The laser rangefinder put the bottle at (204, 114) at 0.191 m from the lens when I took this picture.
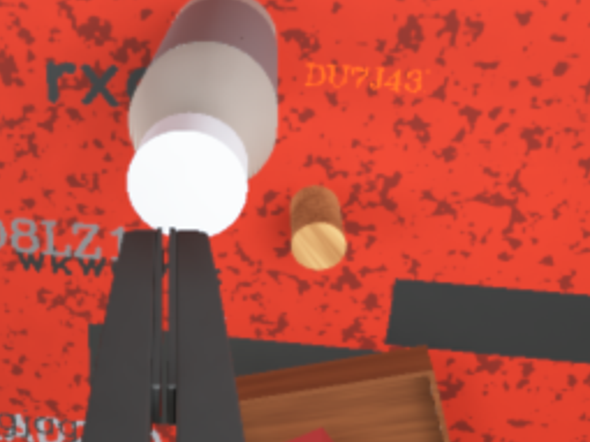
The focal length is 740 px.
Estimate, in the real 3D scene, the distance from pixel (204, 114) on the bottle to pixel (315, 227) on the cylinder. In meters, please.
0.123 m
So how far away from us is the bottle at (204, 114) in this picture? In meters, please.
0.191 m
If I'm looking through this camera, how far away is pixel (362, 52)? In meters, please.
0.305 m
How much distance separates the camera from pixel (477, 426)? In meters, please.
0.402 m
